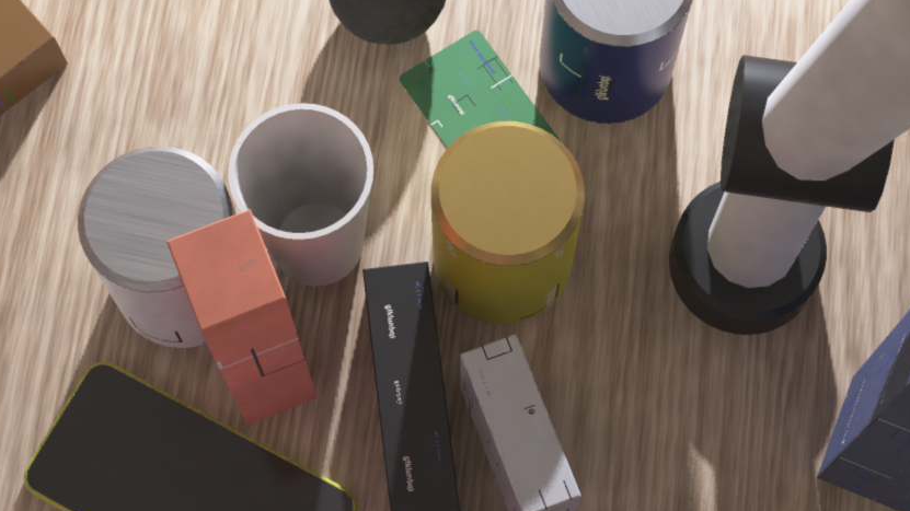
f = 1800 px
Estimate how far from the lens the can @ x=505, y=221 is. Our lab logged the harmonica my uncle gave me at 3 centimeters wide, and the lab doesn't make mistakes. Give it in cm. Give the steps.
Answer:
Physical size ≈ 7.1 cm
Edge pixels: (432, 222), (579, 222)
Size in the image = 579 − 432 = 147 px
Depth = focal length × physical size / size in the image = 1800 × 7.1 / 147 = 86.9 cm
